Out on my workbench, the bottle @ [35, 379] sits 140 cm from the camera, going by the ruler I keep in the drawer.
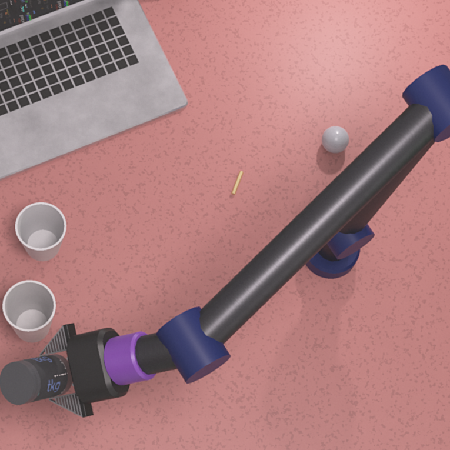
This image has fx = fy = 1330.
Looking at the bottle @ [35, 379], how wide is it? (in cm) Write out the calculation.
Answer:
Distance from the camera ≈ 140.0 cm (given)
Endpoints: (30, 358), (39, 400)
Span in pixels = √((39 - 30)² + (400 - 358)²) = 43 px
Actual span = distance from the camera · span in pixels / focal length = 140.0 · 43 / 1330 = 4.5 cm
